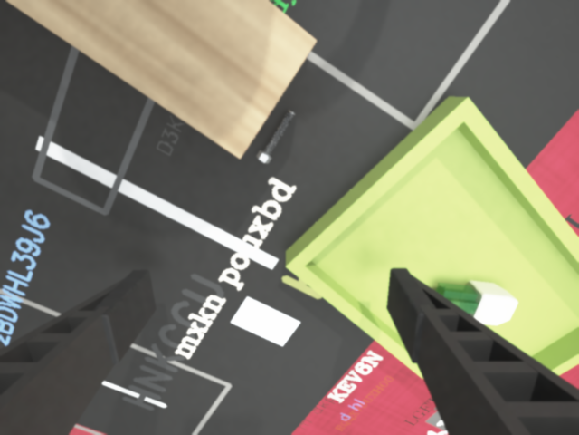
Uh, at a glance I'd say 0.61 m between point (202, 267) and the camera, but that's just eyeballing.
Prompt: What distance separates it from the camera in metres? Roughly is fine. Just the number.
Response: 0.14

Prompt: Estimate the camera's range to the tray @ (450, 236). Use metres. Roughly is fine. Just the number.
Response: 0.14

